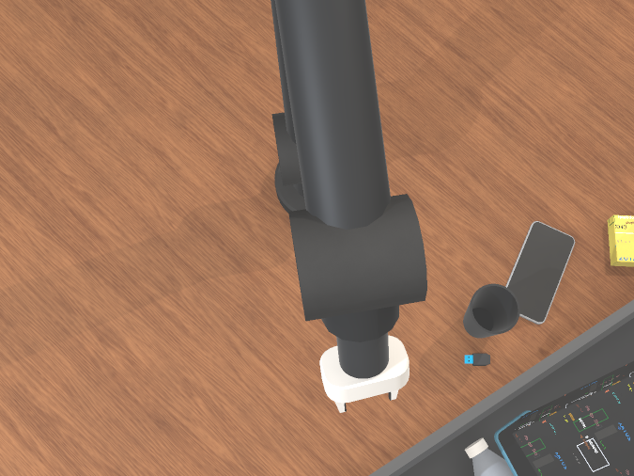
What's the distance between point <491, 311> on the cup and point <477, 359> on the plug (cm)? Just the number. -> 7.3
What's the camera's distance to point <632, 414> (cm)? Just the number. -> 80.5
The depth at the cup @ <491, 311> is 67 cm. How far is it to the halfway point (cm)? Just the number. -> 33.5
